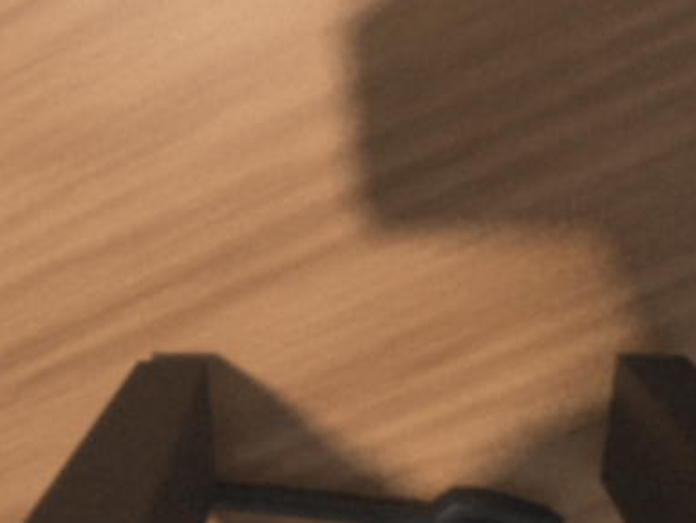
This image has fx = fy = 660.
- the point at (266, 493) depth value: 9.6cm
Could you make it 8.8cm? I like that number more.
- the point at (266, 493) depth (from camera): 9.6cm
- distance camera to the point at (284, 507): 9.5cm
